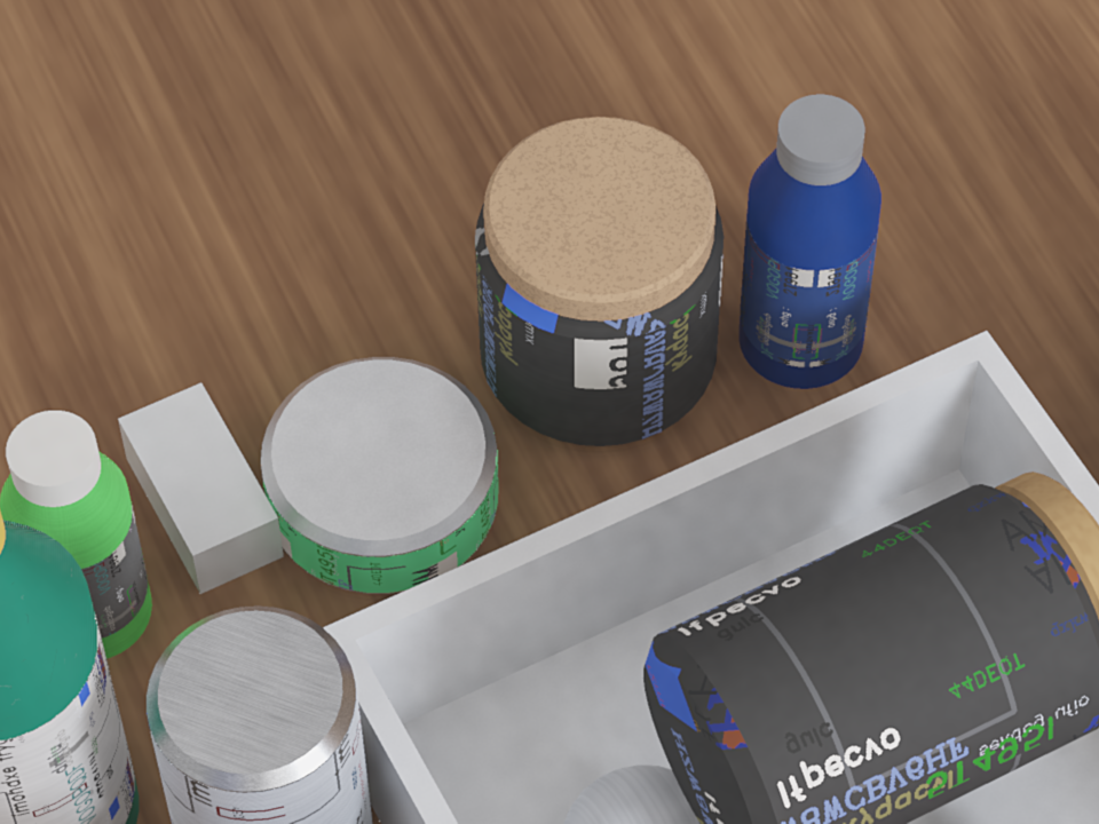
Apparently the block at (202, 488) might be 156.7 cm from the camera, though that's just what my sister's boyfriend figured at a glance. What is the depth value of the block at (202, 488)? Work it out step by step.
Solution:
True size ≈ 3.7 cm
Edge pixels: (155, 512), (246, 463)
Size in pixels = sqrt((246 - 155)^2 + (512 - 463)^2) = 103 px
Focal length ≈ 3320 px
Depth = focal length * true size / size in pixels = 3320 * 3.7 / 103 = 119.3 cm
